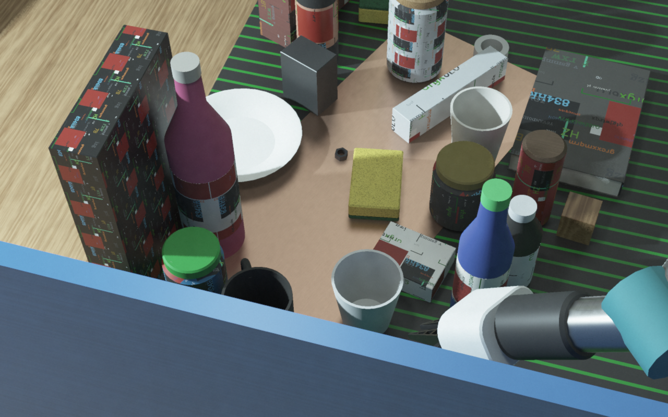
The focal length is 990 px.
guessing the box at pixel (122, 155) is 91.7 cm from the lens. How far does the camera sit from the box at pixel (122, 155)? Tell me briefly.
The box at pixel (122, 155) sits about 103.2 cm away.
